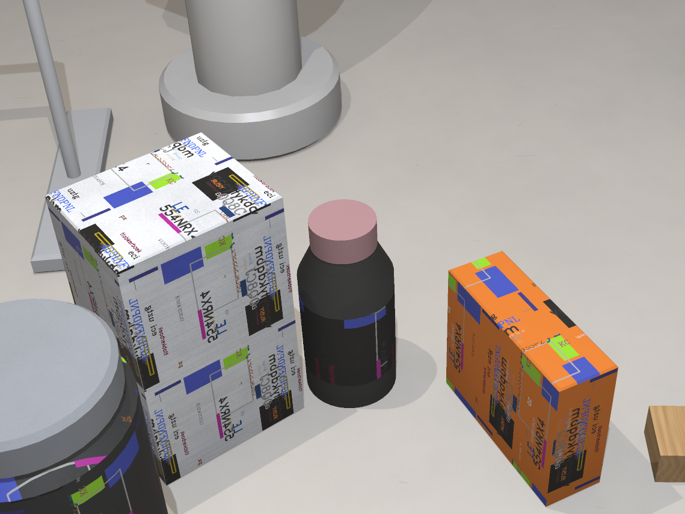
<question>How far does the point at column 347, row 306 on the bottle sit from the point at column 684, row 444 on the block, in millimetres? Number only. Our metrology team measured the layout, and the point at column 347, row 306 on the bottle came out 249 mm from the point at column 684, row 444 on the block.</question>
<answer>249</answer>
